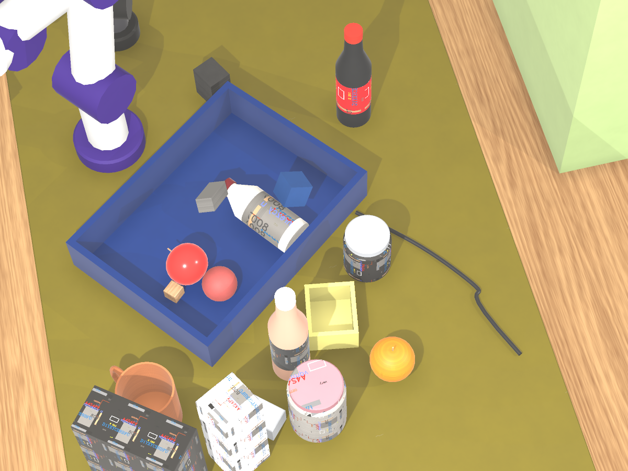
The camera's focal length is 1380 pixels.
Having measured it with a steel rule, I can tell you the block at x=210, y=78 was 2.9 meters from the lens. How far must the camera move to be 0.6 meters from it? That would be 2.3 meters.
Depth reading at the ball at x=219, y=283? The distance from the camera to the ball at x=219, y=283 is 2.7 meters.
